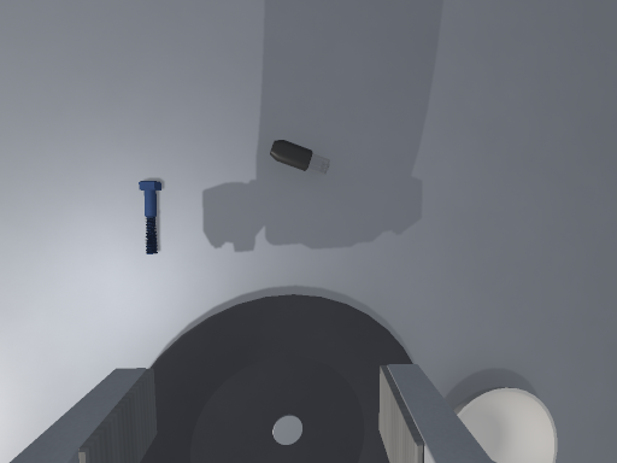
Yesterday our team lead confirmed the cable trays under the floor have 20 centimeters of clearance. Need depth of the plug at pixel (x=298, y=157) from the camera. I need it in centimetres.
approximately 28.6 centimeters
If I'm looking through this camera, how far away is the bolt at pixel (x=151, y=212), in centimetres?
approximately 26.5 centimeters
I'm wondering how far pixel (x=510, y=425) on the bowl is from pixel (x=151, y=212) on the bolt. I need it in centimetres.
approximately 36.1 centimeters
